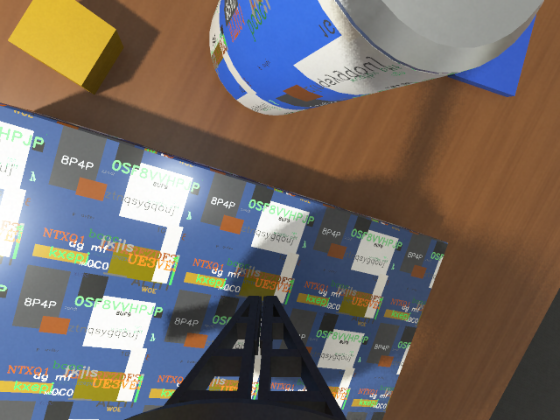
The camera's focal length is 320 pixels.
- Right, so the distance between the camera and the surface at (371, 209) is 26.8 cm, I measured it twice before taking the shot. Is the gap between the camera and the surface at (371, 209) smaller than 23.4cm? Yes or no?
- no
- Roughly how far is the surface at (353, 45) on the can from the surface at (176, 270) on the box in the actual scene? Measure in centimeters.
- roughly 14cm
